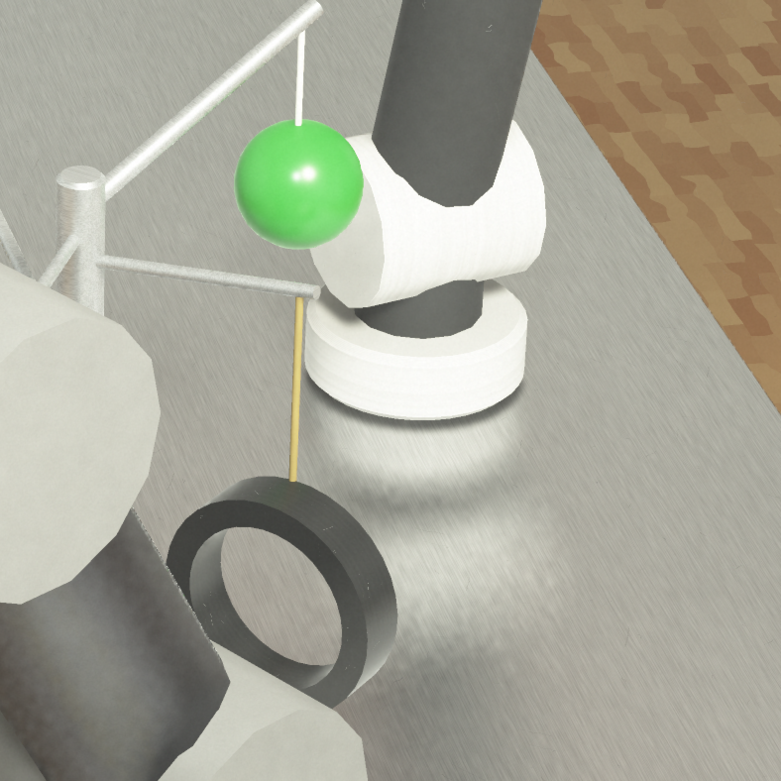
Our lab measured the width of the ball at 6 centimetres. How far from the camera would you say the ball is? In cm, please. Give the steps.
Physical size = 6.0 cm (your figure)
Edges: (234, 184), (363, 184)
Apparent size = 363 - 234 = 129 px
Focal length ≈ 4450 px
Depth = focal length · physical size / apparent size = 4450 · 6.0 / 129 = 207.0 cm
